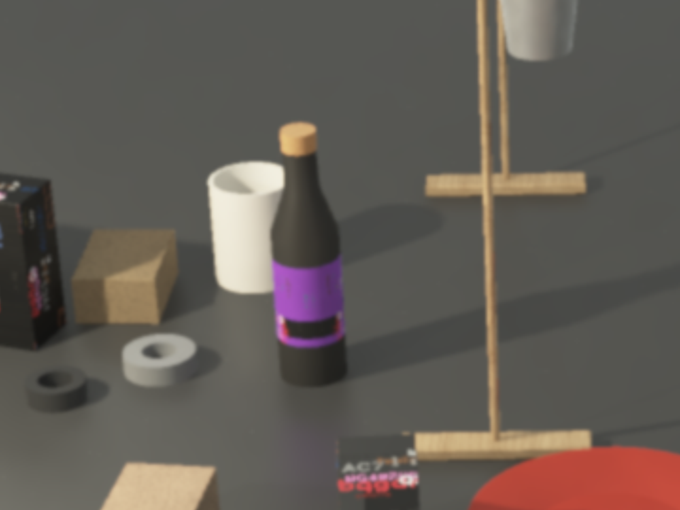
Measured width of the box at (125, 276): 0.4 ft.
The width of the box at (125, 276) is 0.4 ft.
